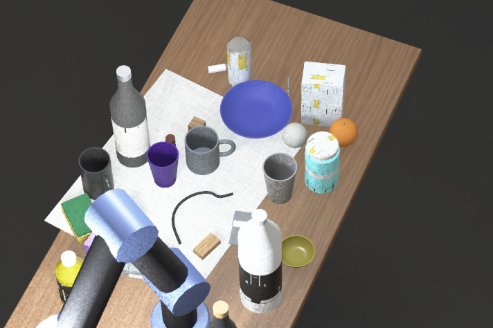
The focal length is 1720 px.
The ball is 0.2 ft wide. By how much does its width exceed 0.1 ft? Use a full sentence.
That comes to 0.1 ft.
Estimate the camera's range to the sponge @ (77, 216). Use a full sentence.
The distance between the lens and the sponge @ (77, 216) is 13.8 ft.
